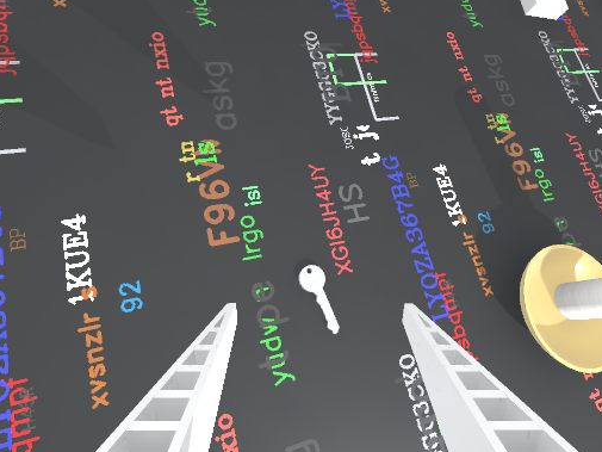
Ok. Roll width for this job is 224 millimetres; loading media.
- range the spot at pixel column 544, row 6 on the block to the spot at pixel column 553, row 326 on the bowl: 356 millimetres.
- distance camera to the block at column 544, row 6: 399 millimetres.
